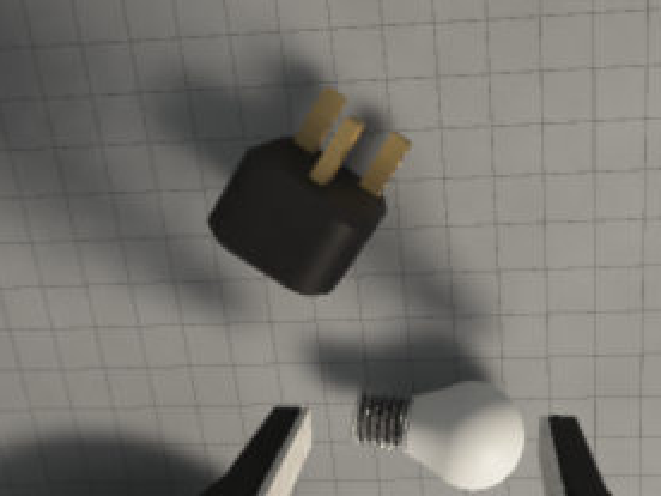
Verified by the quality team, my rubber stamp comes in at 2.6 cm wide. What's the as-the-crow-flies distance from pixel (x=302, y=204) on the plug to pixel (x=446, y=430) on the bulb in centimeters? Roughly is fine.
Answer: 8 cm
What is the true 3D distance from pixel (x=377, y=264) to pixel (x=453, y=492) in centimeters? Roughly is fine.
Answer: 9 cm
